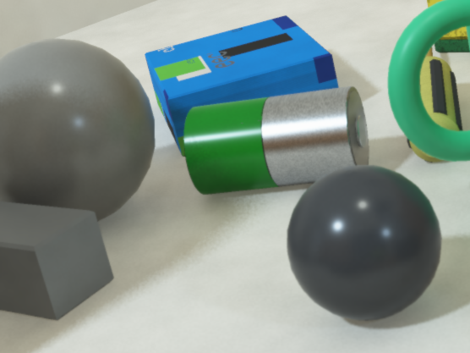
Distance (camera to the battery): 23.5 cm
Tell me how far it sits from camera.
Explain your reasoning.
Distance ≈ 23.5 cm (given)
There's nothing to calculate: the depth is 23.5 cm.
